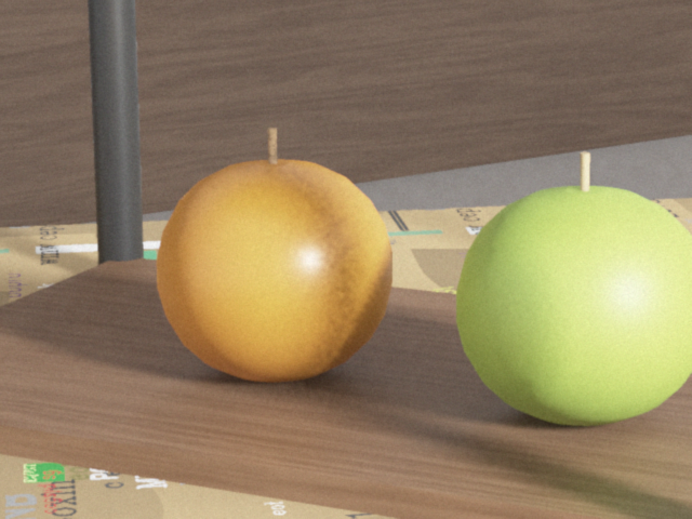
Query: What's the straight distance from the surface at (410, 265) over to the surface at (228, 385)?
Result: 18.1cm
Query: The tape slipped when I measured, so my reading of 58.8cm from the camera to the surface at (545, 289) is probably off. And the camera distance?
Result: 60.5cm
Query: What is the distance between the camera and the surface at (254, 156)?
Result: 466.5cm
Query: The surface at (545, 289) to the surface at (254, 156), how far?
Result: 407.3cm
